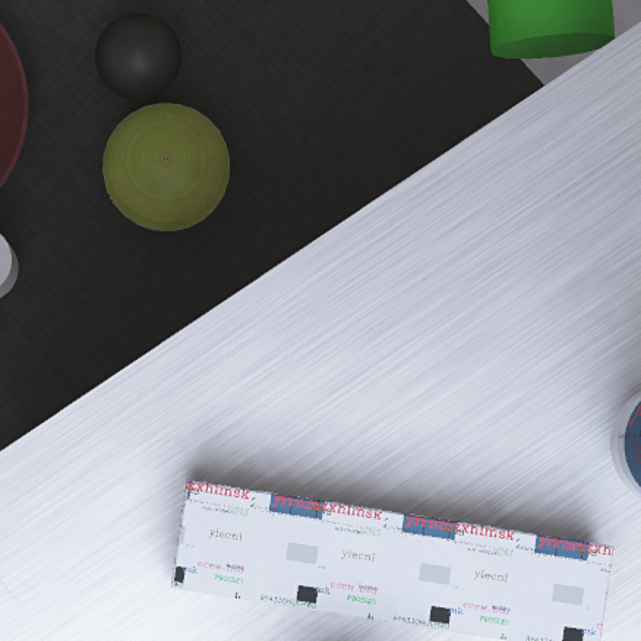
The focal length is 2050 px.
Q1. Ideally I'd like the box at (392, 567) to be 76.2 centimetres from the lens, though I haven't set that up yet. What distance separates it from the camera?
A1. ~88.8 centimetres.

